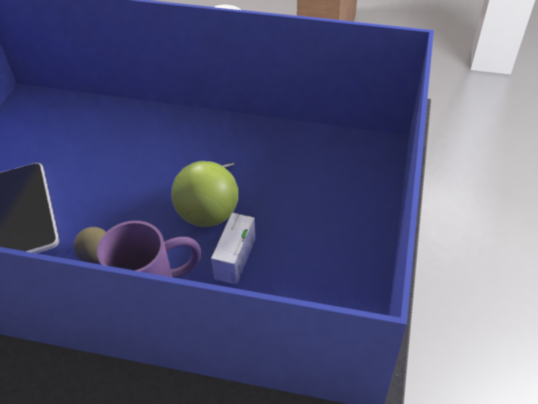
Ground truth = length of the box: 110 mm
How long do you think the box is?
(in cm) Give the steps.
True span = 11.0 cm, as given
So the length is 11.0 cm.
